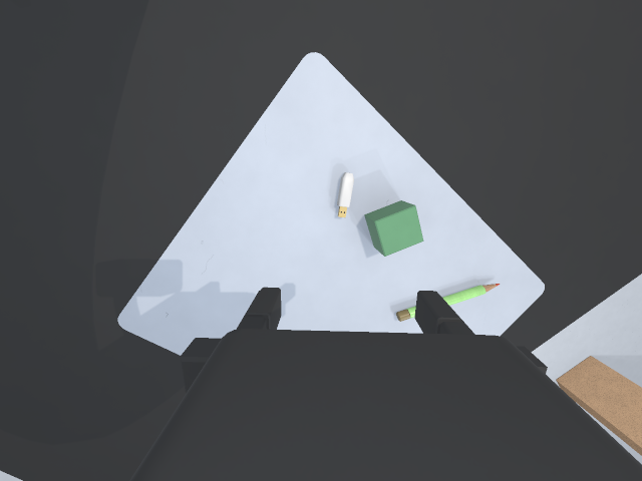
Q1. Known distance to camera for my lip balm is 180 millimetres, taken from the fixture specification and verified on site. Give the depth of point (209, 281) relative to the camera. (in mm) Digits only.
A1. 292

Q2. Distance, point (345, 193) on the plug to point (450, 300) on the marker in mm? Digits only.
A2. 202

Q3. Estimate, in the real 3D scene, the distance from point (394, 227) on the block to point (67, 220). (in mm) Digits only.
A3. 322

